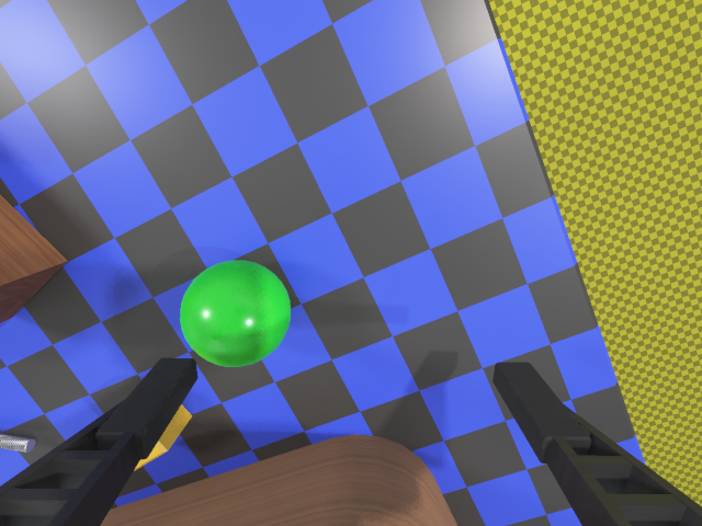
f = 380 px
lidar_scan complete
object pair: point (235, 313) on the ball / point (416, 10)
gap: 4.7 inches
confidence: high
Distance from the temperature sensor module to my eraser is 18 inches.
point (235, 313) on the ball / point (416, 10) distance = 4.7 inches
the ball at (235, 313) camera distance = 5 inches
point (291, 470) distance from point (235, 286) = 3.9 inches
